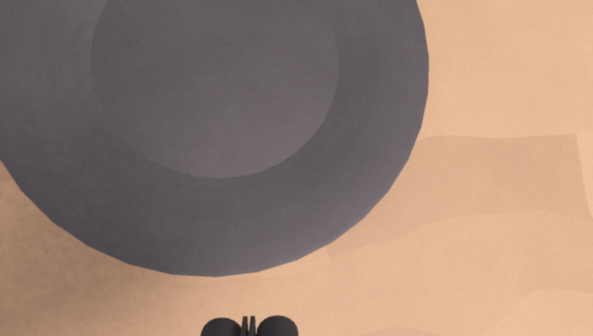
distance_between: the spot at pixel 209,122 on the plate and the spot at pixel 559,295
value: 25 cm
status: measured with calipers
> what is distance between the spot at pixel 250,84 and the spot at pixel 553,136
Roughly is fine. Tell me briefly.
I get 21 cm.
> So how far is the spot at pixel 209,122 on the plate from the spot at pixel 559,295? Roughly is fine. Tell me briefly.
The stated value is 25 cm.
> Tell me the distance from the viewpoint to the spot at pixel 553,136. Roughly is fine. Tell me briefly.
28 cm from the camera.
